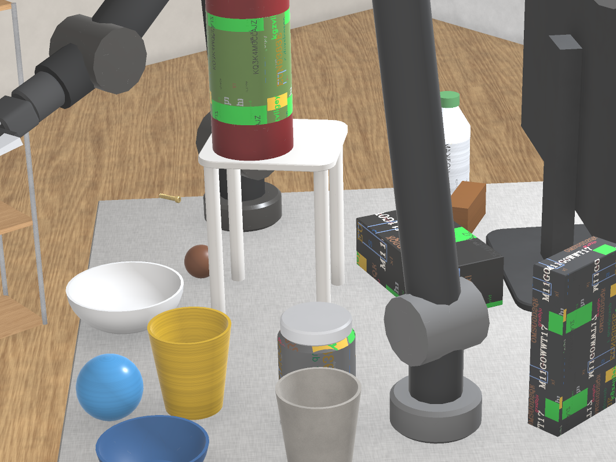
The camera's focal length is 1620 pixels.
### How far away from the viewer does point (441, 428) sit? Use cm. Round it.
155 cm

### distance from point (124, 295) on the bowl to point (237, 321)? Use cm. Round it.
14 cm

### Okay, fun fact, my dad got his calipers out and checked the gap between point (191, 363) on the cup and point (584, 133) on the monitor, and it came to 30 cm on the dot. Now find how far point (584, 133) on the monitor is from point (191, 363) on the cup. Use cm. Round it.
30 cm

